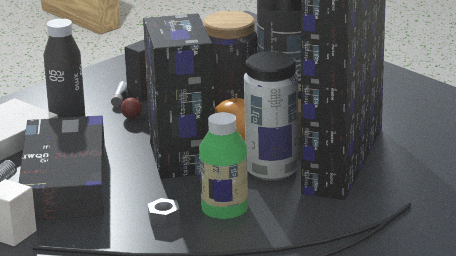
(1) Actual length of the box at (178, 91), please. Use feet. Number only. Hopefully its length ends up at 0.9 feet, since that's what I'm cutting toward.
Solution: 0.6
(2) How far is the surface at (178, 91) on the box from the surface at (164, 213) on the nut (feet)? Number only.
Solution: 0.5
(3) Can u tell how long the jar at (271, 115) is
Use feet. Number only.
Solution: 0.5
